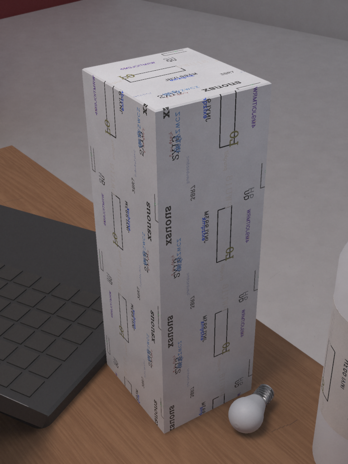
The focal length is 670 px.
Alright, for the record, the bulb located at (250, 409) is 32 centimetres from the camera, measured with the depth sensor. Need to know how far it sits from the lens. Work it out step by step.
Depth ≈ 32.0 cm (as stated)
So the depth is 32.0 cm.
